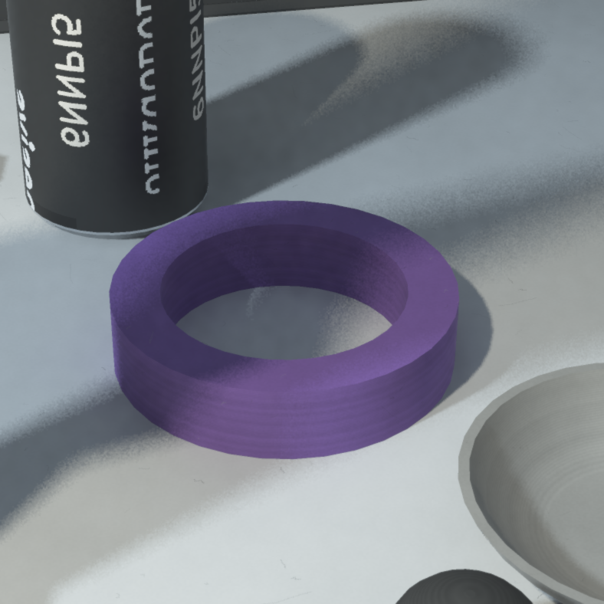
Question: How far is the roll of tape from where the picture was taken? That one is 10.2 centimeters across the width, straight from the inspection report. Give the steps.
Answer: Real span ≈ 10.2 cm (given)
Endpoints: (112, 329), (456, 329)
Apparent span = 456 - 112 = 344 px
Focal length ≈ 1610 px
Depth = focal length × real span / apparent span = 1610 × 10.2 / 344 = 47.7 cm
